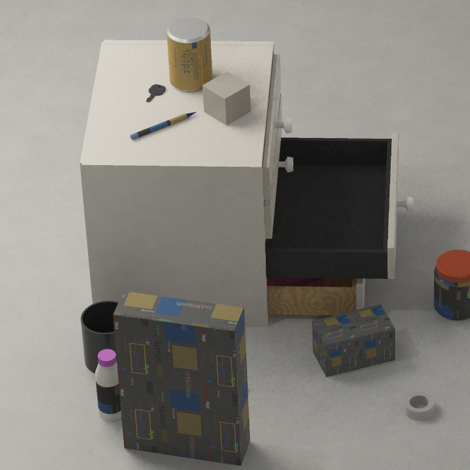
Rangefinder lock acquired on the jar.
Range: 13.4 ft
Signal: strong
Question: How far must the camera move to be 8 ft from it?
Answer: 5.4 ft.

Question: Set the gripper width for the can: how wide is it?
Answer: Approx. 0.2 ft.

